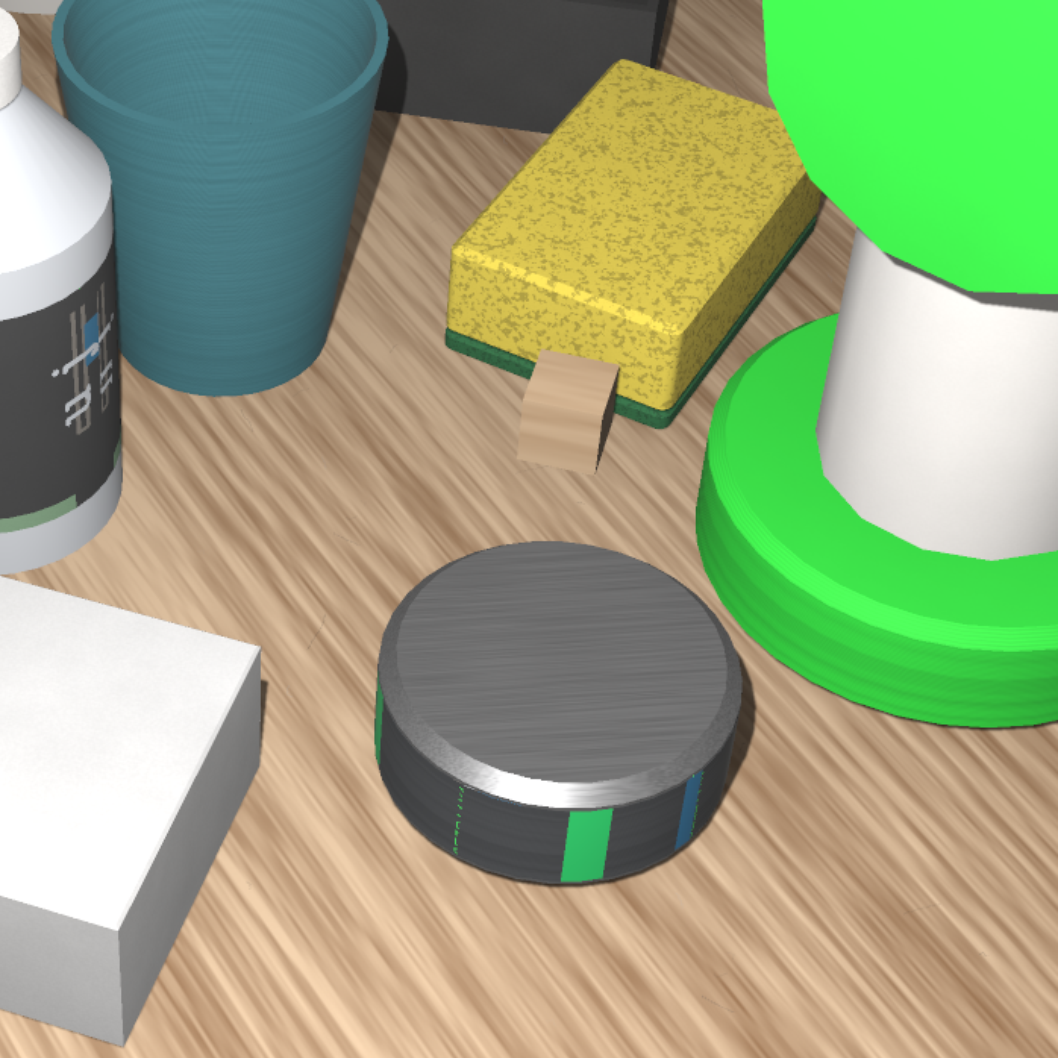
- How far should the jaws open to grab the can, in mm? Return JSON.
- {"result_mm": 83}
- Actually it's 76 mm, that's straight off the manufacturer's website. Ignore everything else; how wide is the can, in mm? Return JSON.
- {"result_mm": 76}
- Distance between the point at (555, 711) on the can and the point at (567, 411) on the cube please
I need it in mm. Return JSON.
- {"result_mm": 110}
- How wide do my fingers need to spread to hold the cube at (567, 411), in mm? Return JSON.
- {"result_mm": 21}
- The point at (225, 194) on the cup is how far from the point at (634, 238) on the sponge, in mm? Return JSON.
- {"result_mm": 113}
